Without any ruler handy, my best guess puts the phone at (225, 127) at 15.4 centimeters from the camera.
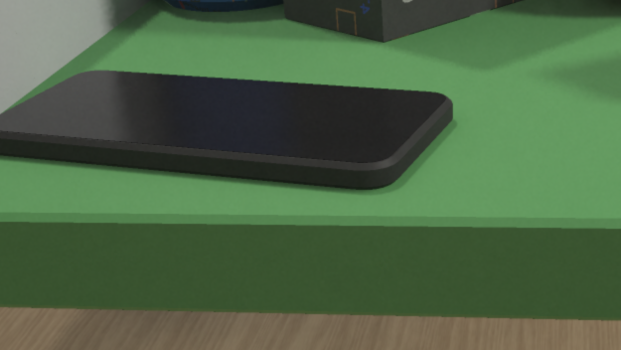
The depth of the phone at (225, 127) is 38.9 centimeters.
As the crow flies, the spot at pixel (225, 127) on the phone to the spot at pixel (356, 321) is 147.8 centimeters.
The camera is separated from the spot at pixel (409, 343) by 177.4 centimeters.
